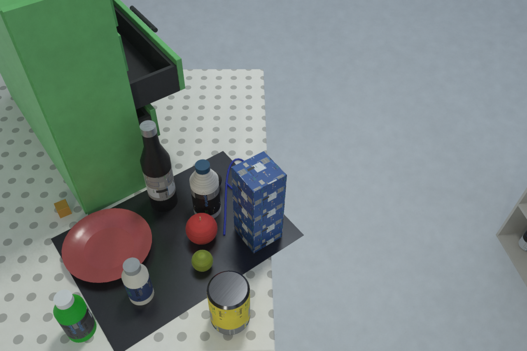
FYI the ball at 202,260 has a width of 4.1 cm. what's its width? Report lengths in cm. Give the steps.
Physical size = 4.1 cm (from the question)
There's nothing to calculate: the width is 4.1 cm.
